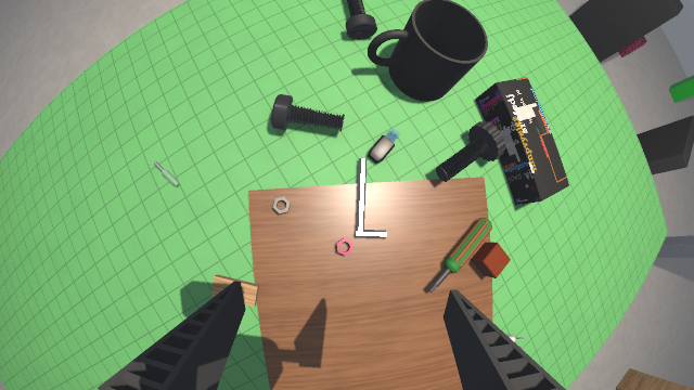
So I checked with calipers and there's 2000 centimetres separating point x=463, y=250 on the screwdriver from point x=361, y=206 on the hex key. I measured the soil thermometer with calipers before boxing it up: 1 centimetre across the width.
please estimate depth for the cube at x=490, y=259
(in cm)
30.1 centimetres

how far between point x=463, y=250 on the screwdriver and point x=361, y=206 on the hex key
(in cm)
Roughly 12.3 centimetres. The 2000 centimetres figure must have the wrong number or unit.

